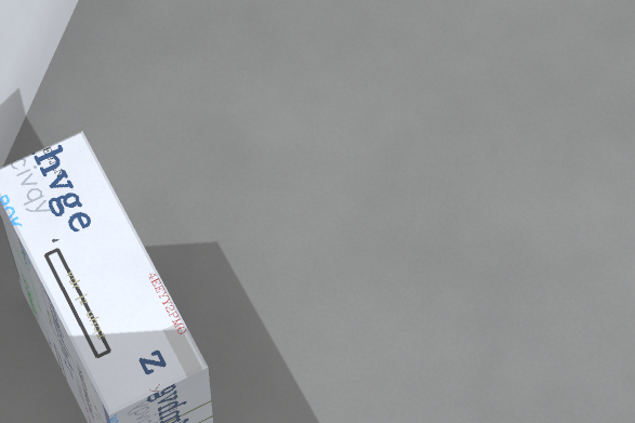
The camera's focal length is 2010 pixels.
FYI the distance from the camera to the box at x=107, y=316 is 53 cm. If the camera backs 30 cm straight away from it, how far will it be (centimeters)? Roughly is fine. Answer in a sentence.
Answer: That would be 83 cm.
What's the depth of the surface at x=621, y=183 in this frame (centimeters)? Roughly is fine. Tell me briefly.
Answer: 65 cm.
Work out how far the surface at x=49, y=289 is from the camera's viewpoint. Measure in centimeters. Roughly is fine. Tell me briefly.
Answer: Depth: 53 cm.
